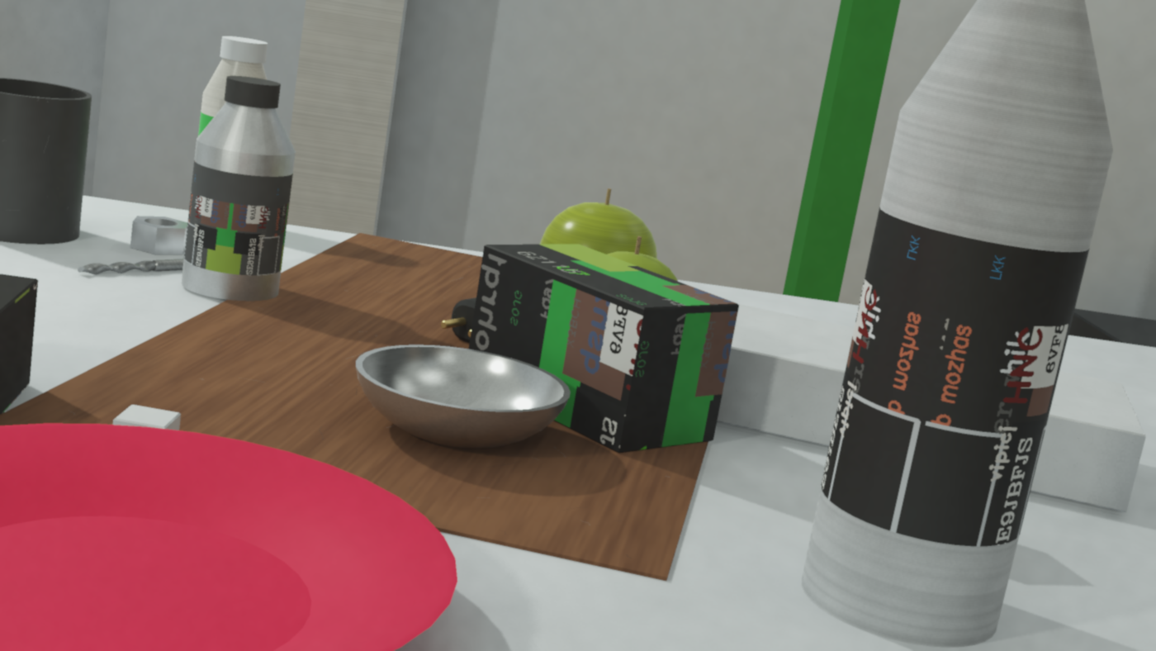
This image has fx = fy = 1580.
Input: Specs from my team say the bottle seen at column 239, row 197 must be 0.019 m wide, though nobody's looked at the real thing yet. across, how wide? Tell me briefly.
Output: The bottle seen at column 239, row 197 measures 0.054 m across.
